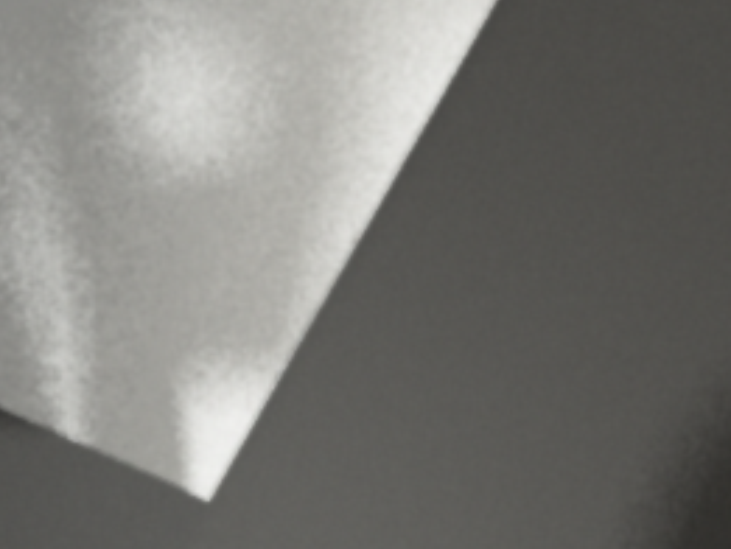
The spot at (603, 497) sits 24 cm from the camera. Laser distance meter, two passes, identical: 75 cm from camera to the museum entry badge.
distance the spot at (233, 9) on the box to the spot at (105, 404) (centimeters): 5
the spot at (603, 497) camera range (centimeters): 24
